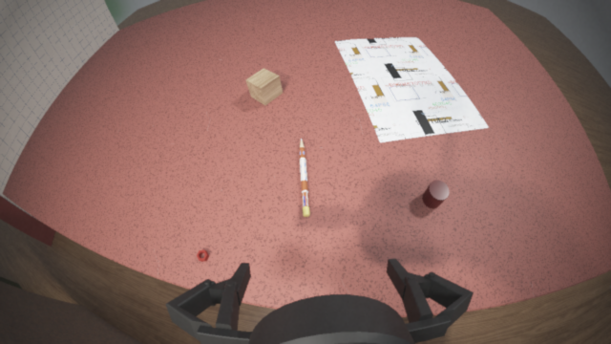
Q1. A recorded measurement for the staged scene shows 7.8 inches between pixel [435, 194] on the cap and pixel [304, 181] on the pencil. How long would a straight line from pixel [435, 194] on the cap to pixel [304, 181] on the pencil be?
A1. 7.8 inches

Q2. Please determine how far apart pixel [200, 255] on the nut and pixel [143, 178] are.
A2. 8.8 inches

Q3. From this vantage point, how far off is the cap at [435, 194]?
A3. 12.3 inches

